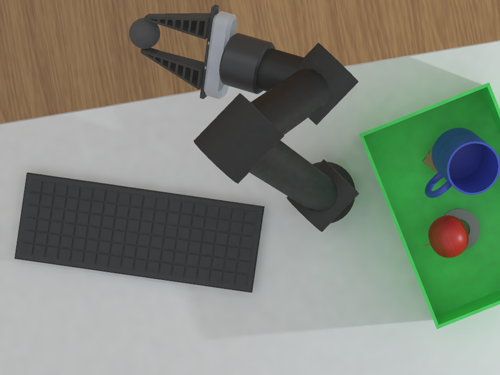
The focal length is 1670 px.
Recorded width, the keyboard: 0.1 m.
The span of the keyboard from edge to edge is 0.1 m.
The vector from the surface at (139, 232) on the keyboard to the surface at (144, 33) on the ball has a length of 0.35 m.
